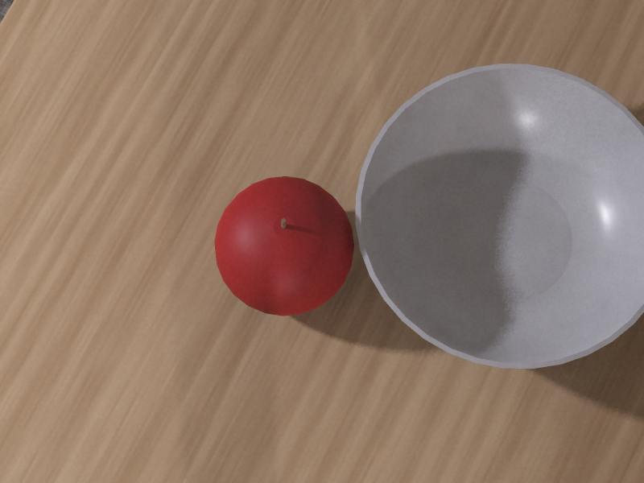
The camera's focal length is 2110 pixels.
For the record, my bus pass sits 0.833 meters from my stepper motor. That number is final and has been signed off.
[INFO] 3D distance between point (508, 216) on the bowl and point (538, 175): 0.03 meters
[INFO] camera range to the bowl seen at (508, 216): 1.222 meters
